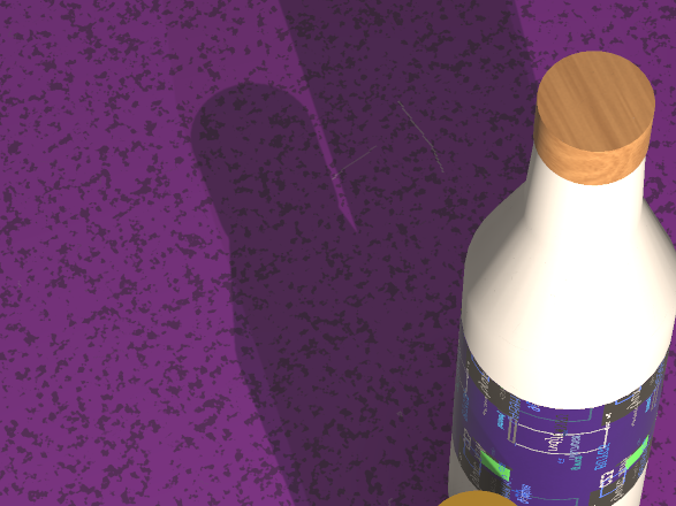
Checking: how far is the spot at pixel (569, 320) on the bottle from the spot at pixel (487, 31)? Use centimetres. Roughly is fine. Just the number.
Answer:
25
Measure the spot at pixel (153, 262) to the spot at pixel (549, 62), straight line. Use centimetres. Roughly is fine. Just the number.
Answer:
15
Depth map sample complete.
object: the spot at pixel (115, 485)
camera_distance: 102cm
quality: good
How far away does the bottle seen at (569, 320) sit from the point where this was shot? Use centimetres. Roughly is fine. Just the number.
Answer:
88
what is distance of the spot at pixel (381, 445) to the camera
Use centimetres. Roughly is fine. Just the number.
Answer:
103
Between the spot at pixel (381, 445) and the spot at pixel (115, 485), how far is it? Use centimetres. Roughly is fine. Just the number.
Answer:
8
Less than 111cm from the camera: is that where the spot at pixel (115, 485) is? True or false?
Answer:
true
